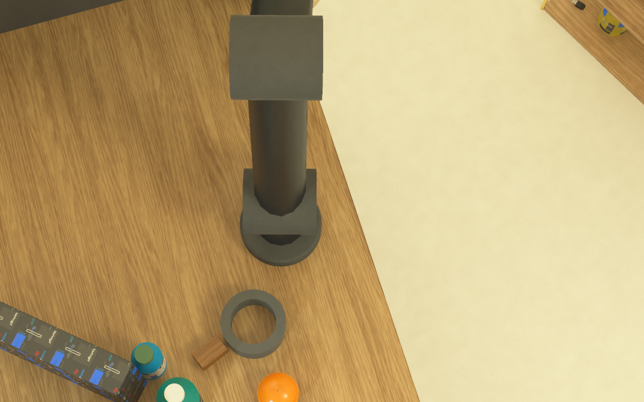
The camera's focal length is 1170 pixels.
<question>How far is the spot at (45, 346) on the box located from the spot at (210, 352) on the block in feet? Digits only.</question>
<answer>0.9</answer>
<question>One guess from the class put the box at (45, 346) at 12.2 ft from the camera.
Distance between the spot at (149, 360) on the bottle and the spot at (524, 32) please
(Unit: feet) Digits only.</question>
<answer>5.3</answer>
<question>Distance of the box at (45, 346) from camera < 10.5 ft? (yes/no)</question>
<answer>Yes.</answer>
